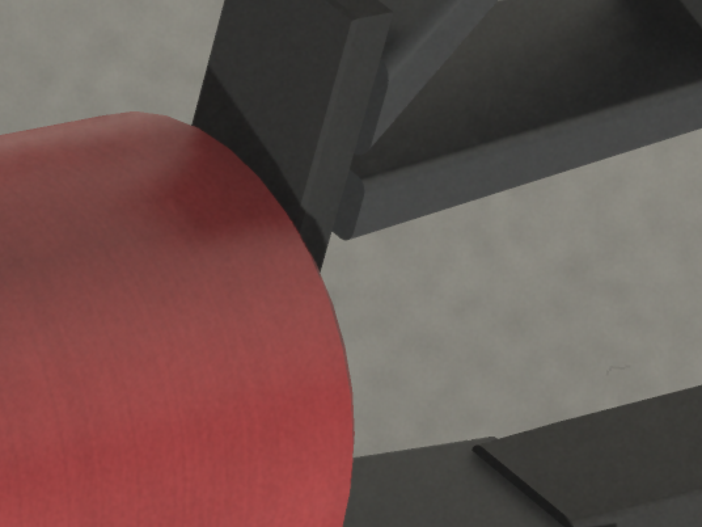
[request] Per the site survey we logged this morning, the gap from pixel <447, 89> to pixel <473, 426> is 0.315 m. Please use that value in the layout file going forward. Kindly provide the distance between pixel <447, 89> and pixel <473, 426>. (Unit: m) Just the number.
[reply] 0.315
